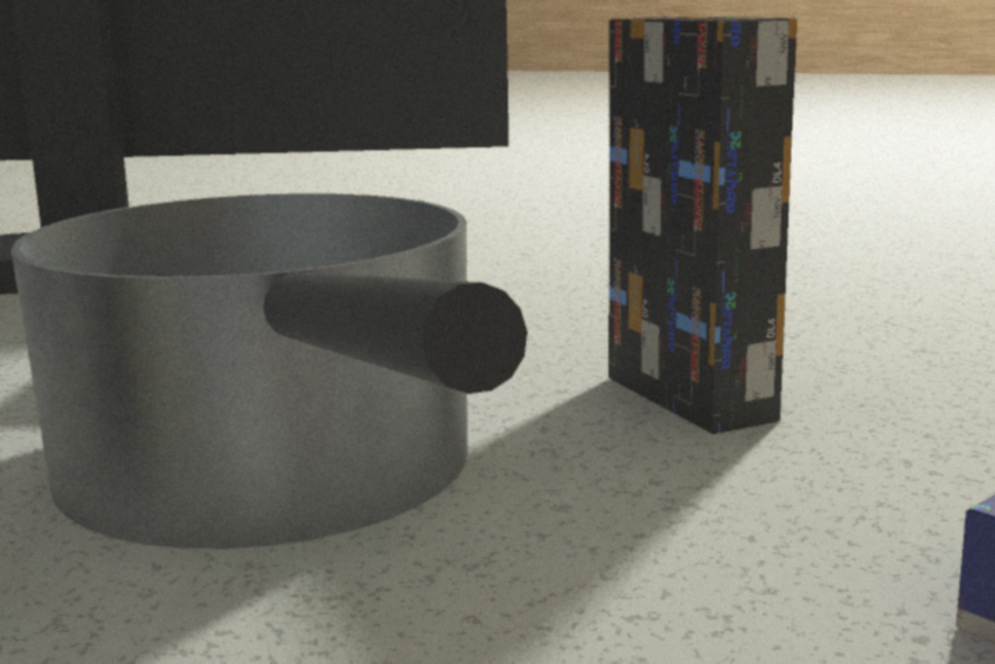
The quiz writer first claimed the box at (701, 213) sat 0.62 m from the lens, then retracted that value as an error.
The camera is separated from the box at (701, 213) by 0.49 m.
